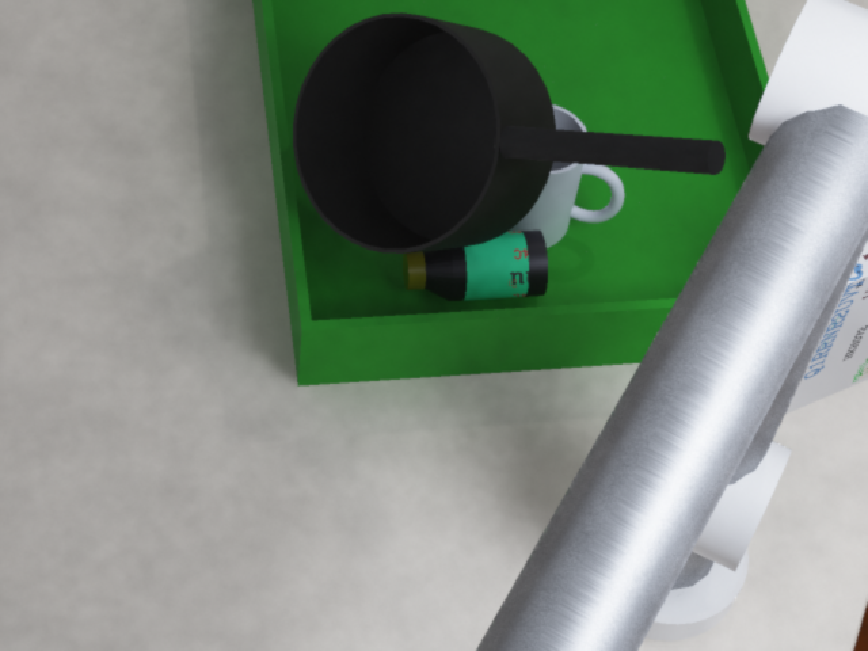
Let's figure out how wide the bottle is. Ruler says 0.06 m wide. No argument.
0.06 m.

